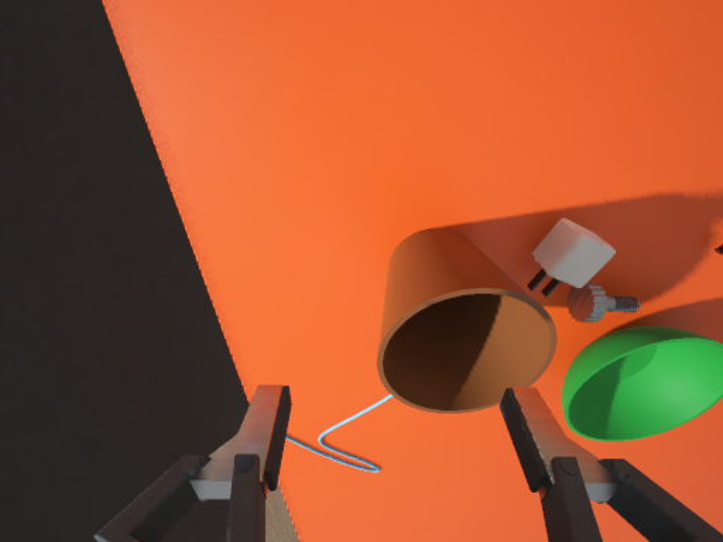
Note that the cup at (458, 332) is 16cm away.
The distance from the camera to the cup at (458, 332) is 16cm.
